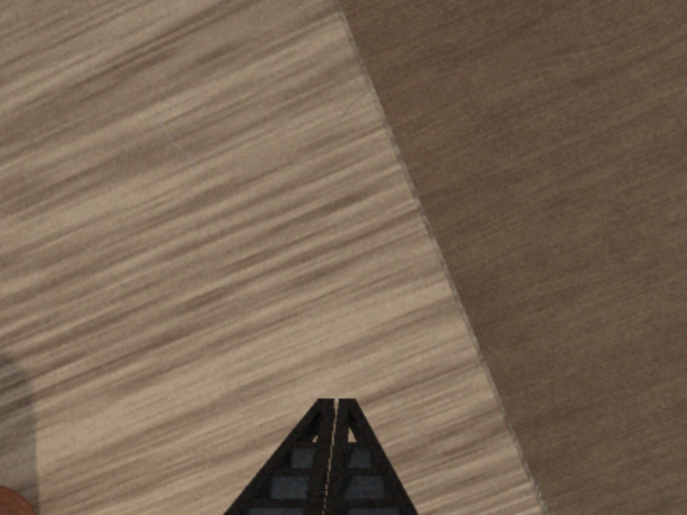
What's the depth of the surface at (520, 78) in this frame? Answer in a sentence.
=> Relative to the camera, the surface at (520, 78) sits at a depth of 81.9 cm.
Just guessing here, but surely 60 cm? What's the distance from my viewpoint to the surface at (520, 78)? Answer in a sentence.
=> Relative to the camera, the surface at (520, 78) sits at a depth of 81.9 cm.
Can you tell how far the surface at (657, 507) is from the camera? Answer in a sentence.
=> The depth of the surface at (657, 507) is 97.4 cm.
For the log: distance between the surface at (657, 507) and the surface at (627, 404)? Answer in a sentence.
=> As the crow flies, the surface at (657, 507) to the surface at (627, 404) is 20.4 cm.
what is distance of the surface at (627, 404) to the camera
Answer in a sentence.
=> Along the camera's viewing axis, the surface at (627, 404) is 93 cm out.
